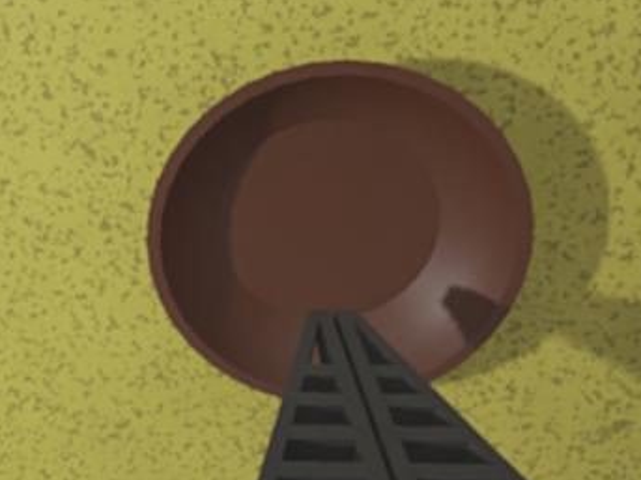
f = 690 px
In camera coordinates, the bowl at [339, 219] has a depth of 6.4 inches.
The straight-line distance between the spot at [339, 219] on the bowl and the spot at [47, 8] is 3.2 inches.
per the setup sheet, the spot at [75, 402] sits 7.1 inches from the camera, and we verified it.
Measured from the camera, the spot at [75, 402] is 7.1 inches away.
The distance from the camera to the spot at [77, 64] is 5.6 inches.
